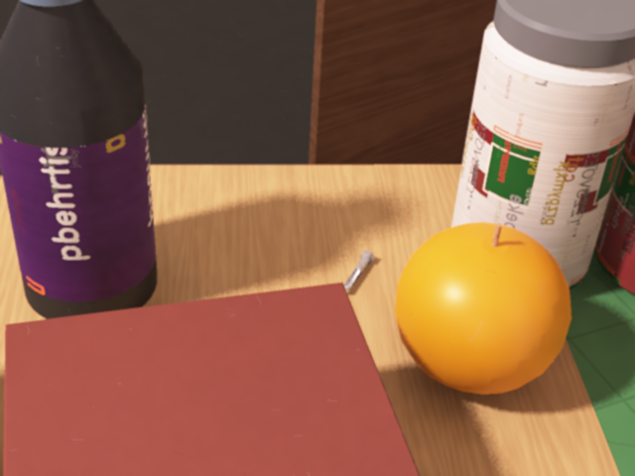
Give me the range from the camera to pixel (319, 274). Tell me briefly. 18.2 inches, roughly.
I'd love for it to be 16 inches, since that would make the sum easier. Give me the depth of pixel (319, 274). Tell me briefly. Roughly 18.2 inches.
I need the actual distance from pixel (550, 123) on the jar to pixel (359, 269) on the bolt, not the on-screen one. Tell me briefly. My estimate is 4.7 inches.
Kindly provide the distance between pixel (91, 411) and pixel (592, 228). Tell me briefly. They're about 9.5 inches apart.
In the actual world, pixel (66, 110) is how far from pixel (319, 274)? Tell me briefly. 6.1 inches or so.
